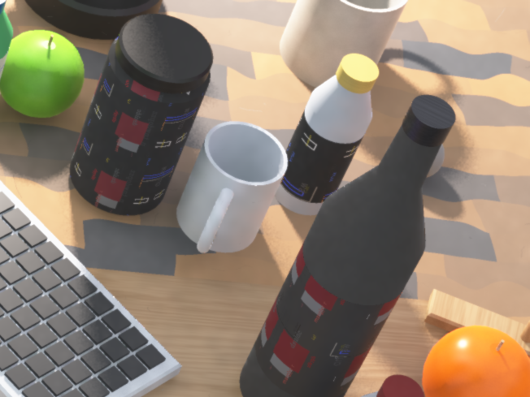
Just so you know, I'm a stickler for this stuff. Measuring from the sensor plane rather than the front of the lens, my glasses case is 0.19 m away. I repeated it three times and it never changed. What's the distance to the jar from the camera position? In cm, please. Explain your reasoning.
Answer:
Real size ≈ 7.7 cm
Opposite edges: (93, 95), (188, 133)
Apparent size = √((188 − 93)² + (133 − 95)²) = 102 px
Focal length ≈ 2080 px
Distance from the camera = focal length × real size ÷ apparent size = 2080 × 7.7 ÷ 102 = 157.0 cm
